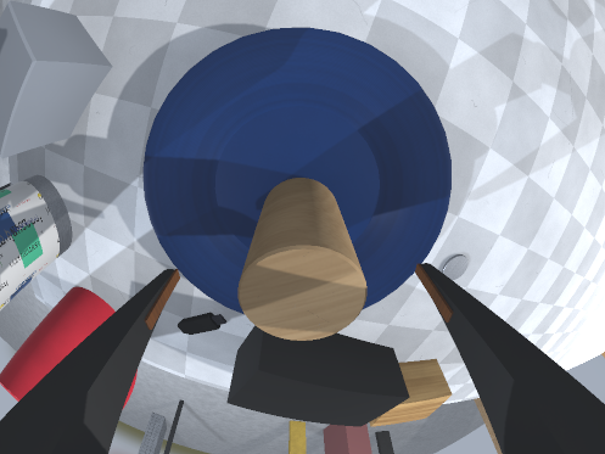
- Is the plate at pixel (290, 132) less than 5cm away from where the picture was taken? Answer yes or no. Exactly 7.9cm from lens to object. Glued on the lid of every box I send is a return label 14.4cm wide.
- no
